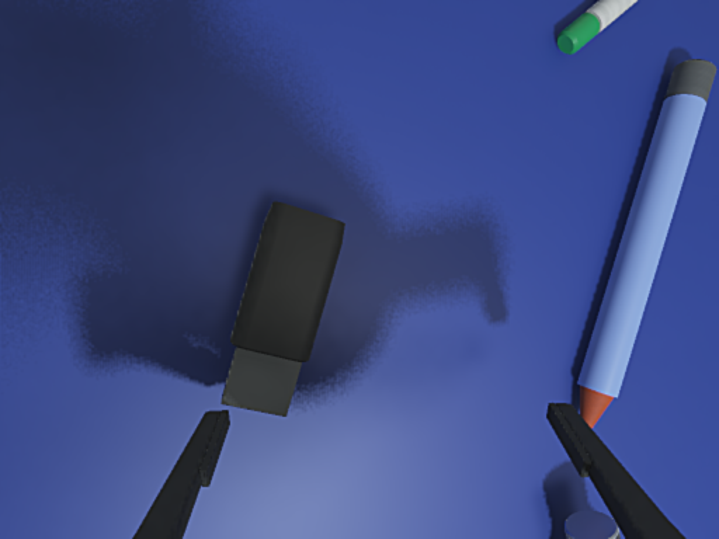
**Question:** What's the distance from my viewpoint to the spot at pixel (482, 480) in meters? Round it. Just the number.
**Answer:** 0.17

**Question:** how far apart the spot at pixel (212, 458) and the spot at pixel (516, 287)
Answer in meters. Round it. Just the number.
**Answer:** 0.11

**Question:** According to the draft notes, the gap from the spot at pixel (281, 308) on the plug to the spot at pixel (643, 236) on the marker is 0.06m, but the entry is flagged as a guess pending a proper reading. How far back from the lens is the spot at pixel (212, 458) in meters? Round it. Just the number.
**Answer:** 0.11

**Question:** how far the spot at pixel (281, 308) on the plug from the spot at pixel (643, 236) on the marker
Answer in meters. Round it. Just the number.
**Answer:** 0.13

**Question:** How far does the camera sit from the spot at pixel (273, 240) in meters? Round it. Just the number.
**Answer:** 0.13

